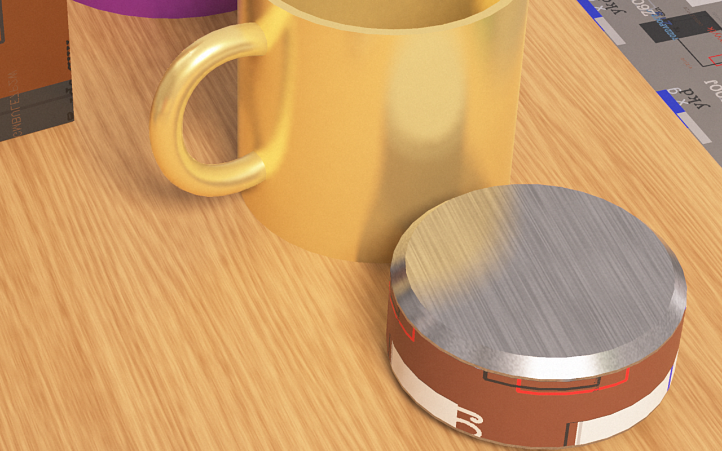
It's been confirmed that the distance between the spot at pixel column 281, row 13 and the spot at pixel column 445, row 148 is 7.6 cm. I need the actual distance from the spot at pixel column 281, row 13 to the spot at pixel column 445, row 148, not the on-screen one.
7.6 cm.
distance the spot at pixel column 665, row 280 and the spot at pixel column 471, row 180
9 cm.
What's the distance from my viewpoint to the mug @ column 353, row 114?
70.8 cm.
